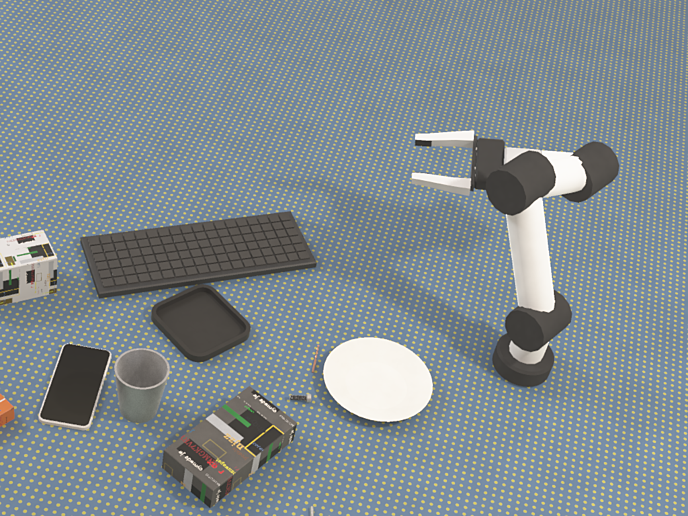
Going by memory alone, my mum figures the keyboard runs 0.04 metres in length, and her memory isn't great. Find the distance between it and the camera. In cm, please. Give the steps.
Real size ~ 35.7 cm
Endpoints: (88, 268), (303, 237)
Size in the image = sqrt((303 - 88)**2 + (268 - 237)**2) = 217 px
Focal length ~ 1240 px
Depth = focal length * real size / size in the image = 1240 * 35.7 / 217 = 204.0 cm
